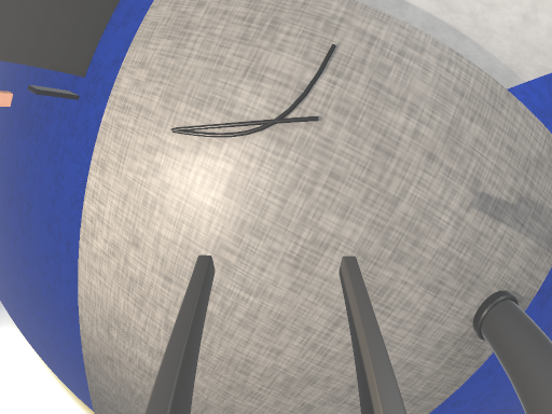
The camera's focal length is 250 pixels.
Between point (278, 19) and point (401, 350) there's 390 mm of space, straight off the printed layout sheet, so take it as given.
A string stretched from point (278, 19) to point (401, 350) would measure 390 mm.
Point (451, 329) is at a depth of 225 mm.
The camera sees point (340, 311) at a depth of 249 mm.
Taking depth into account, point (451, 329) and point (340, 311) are 144 mm apart.
